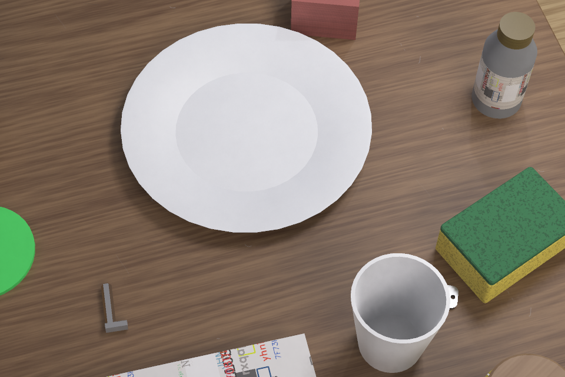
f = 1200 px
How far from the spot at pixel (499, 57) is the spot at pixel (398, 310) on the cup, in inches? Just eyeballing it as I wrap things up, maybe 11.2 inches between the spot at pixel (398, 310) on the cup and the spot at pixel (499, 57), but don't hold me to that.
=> 9.2
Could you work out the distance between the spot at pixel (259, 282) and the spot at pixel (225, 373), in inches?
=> 3.7
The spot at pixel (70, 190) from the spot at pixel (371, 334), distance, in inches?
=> 12.3
